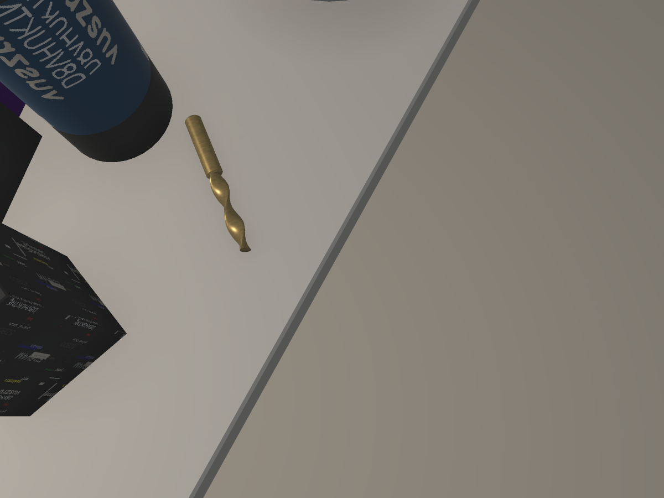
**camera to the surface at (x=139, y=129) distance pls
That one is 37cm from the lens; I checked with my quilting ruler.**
I'll go with the given 37cm.

